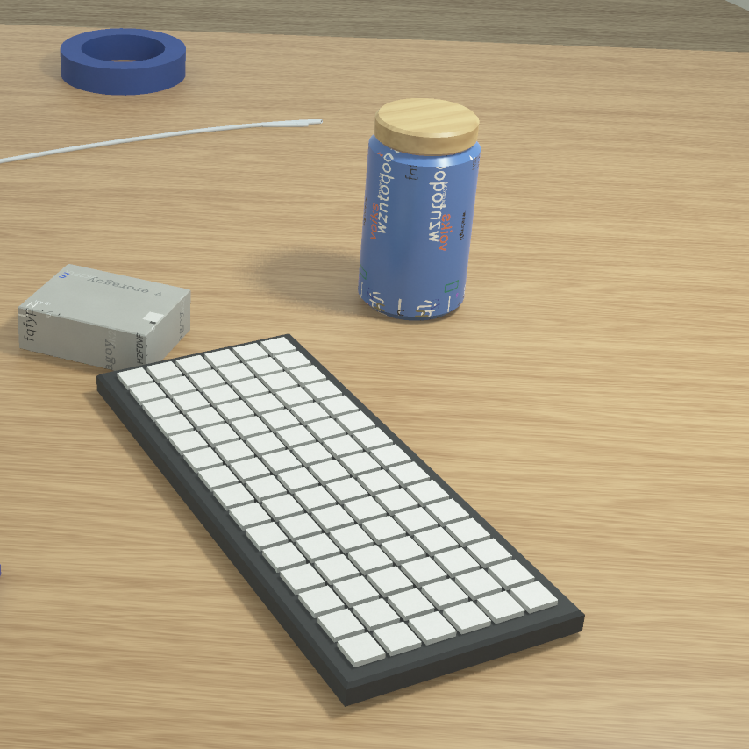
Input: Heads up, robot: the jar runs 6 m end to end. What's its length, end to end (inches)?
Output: I think there's been a mix-up: it looks like 6 inches, not 6 m.
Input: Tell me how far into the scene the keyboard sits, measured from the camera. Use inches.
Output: Around 32 inches.
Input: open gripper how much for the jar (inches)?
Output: Around 3 inches.
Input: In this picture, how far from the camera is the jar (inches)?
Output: Around 38 inches.
